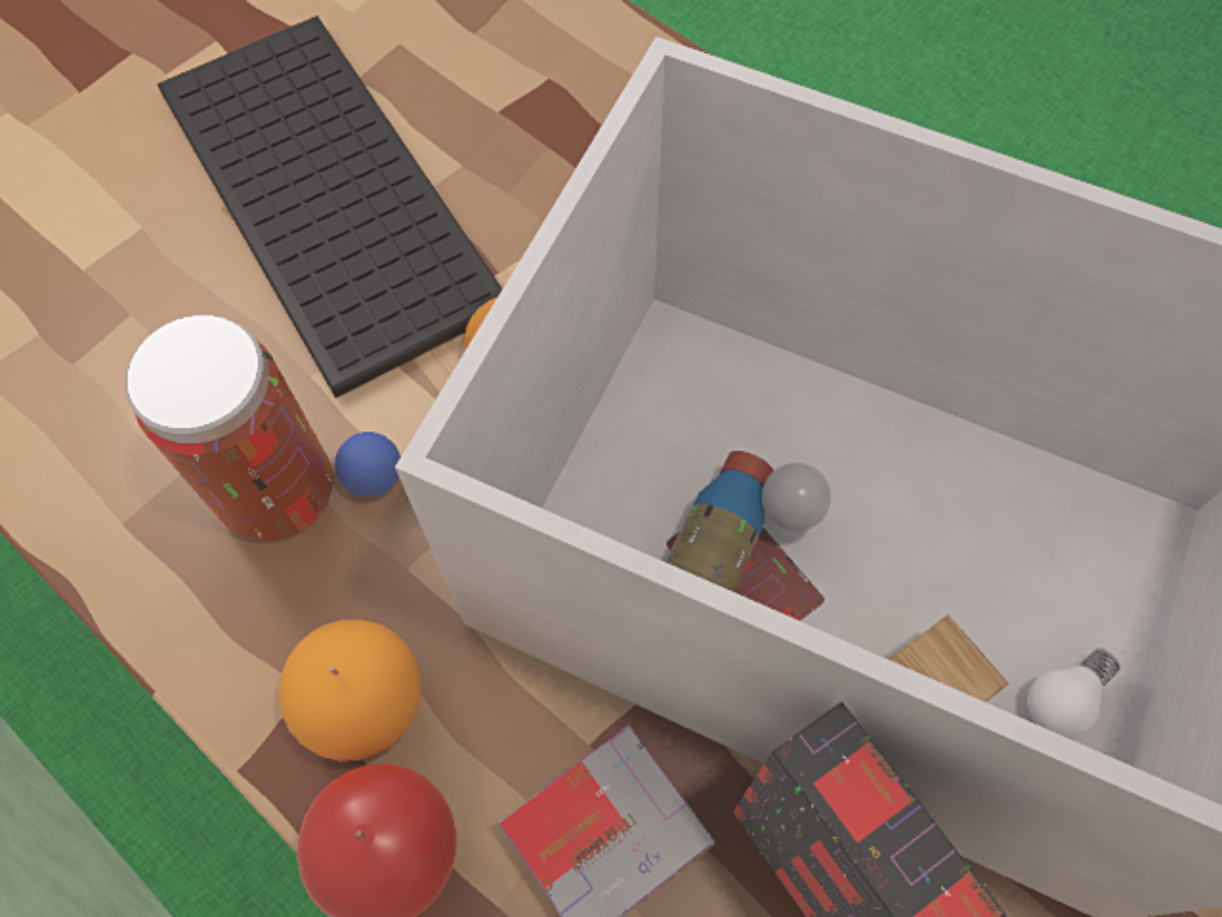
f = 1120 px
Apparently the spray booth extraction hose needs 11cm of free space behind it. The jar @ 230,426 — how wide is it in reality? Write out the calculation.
Depth: about 58.1 cm
Edge pixels: (180, 472), (286, 381)
Apparent size = sqrt((286 - 180)^2 + (472 - 381)^2) = 140 px
Physical size = depth * apparent size / focal length = 58.1 * 140 / 1120 = 7.3 cm
